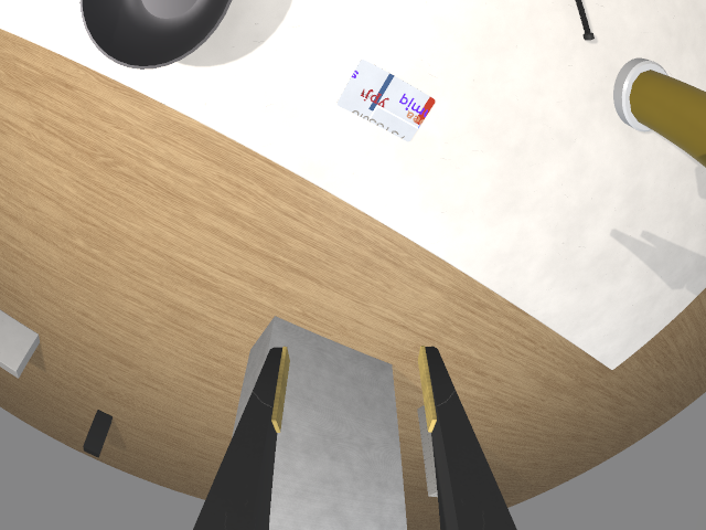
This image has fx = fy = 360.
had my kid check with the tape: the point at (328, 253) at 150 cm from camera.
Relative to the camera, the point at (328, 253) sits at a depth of 150 cm.
